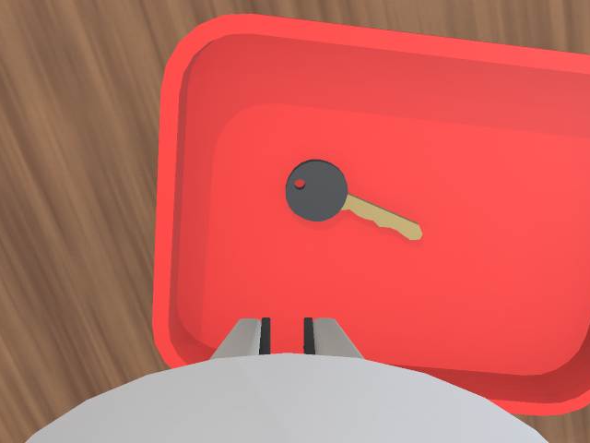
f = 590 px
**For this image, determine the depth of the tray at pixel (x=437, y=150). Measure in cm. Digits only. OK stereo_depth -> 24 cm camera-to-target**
24

